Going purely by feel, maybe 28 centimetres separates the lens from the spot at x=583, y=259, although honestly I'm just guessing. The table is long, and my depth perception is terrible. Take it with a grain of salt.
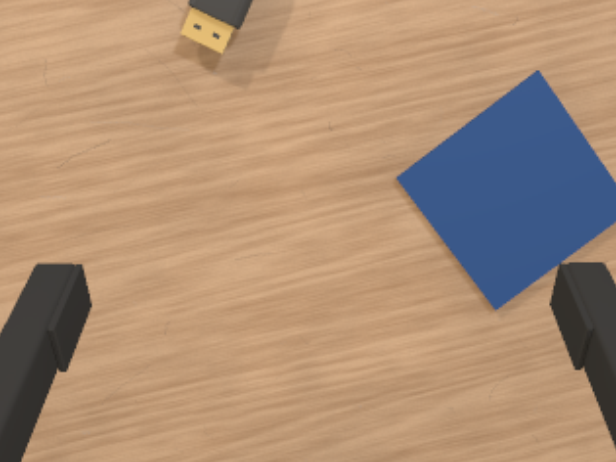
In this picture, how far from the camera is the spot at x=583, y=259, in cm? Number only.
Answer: 25
